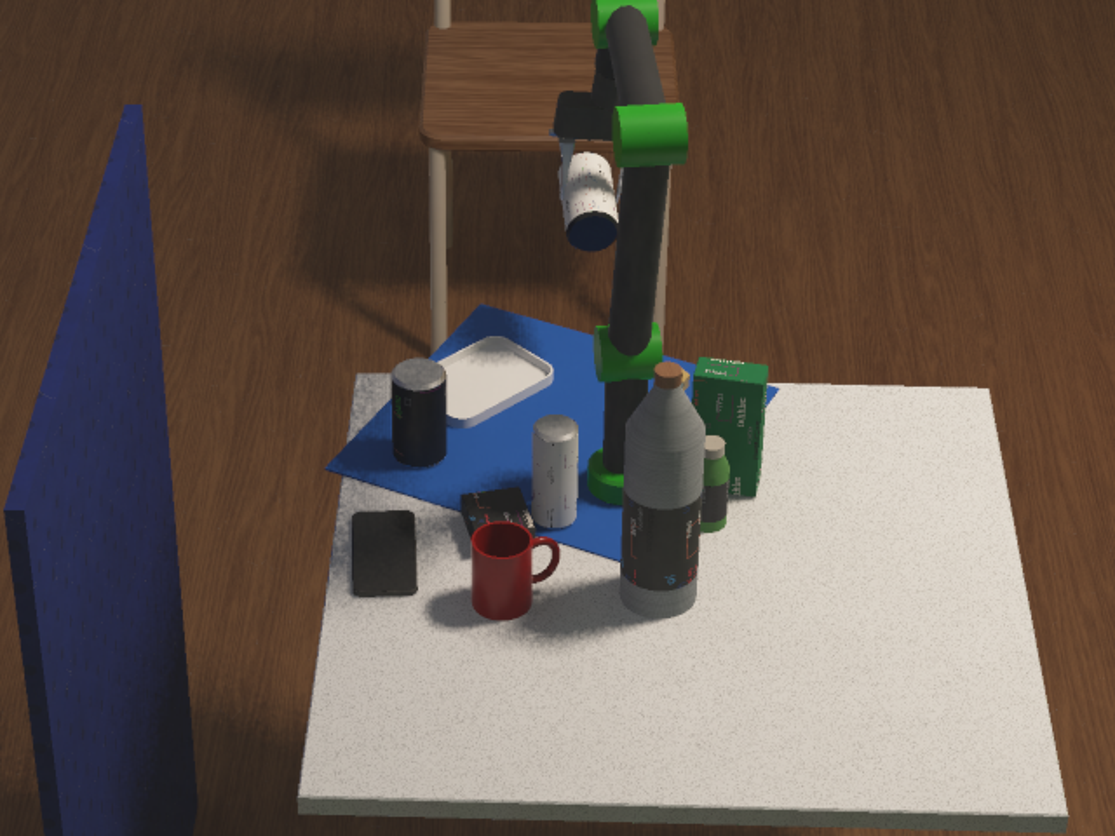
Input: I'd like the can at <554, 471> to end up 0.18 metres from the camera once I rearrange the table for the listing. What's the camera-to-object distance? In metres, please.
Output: 3.23 metres
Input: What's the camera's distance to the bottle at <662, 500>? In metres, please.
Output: 3.06 metres
